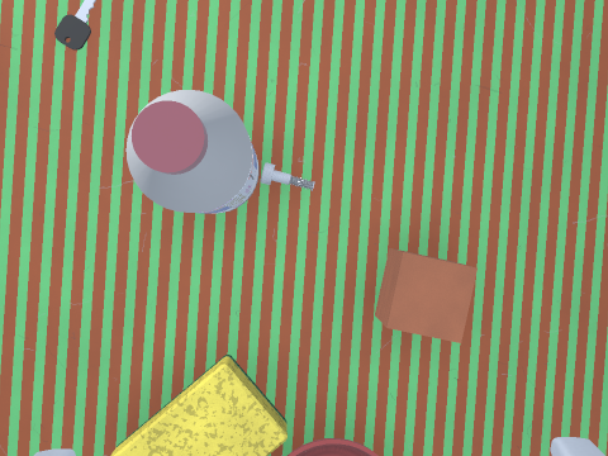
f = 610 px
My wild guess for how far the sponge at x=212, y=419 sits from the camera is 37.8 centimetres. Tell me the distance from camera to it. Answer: I'd say 42.2 centimetres.
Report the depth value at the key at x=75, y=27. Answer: Its depth is about 44.2 centimetres.
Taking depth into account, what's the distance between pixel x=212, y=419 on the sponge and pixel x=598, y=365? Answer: It comes to 29.6 centimetres.
